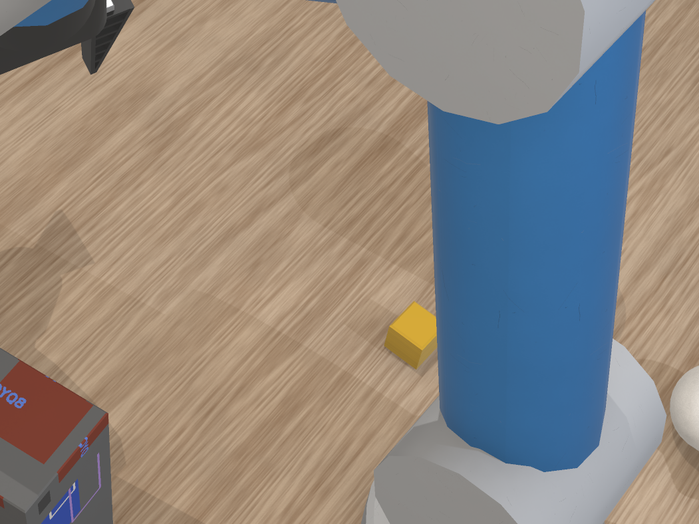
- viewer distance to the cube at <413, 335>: 88 cm.
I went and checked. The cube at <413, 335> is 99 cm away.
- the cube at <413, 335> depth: 99 cm.
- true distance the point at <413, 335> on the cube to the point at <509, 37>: 50 cm.
